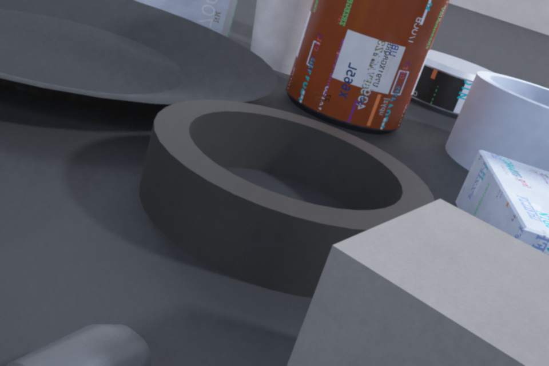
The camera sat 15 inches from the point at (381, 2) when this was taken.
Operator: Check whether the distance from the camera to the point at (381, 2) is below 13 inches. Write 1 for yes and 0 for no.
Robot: 0
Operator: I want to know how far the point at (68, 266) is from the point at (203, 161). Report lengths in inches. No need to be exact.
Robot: 2
